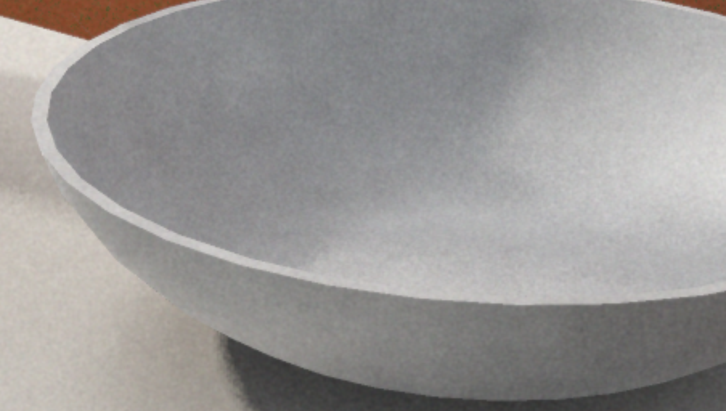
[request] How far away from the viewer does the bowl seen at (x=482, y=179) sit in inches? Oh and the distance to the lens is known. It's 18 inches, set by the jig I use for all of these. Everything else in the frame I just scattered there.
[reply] 18
